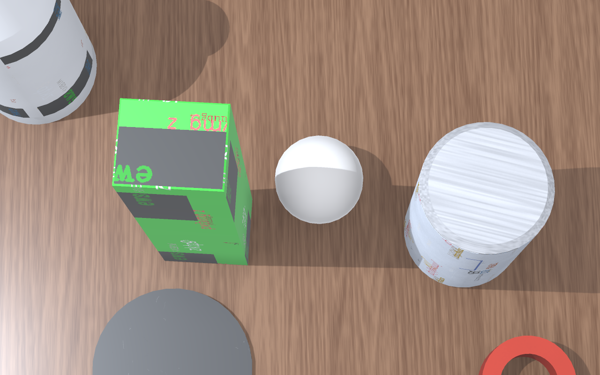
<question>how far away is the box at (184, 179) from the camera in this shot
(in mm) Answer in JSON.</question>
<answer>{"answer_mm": 554}</answer>
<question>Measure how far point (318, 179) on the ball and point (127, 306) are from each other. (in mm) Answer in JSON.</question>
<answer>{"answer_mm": 134}</answer>
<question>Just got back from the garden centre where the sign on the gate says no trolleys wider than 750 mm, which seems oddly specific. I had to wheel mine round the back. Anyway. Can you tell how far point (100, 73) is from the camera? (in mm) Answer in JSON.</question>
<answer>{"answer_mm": 774}</answer>
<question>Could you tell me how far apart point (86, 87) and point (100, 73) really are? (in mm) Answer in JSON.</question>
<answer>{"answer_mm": 17}</answer>
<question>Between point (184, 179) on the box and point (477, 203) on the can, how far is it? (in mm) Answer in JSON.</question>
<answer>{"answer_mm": 155}</answer>
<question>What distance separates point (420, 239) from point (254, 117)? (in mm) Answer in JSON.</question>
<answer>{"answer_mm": 141}</answer>
